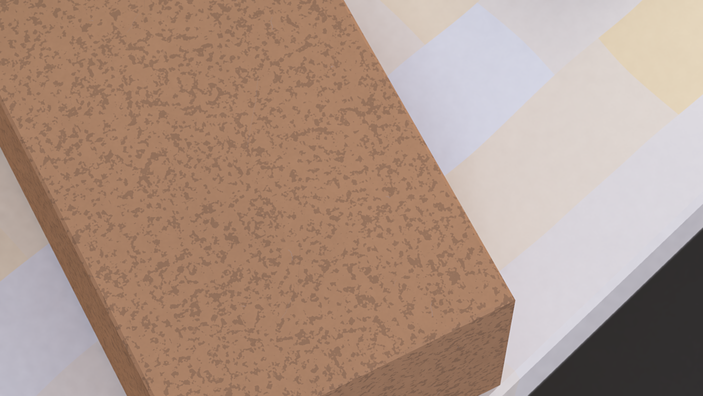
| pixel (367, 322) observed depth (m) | 0.622 |
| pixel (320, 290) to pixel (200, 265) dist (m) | 0.028 |
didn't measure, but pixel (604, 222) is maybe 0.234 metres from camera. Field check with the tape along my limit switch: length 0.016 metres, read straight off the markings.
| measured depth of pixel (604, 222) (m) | 0.7 |
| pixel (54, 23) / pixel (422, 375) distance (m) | 0.121 |
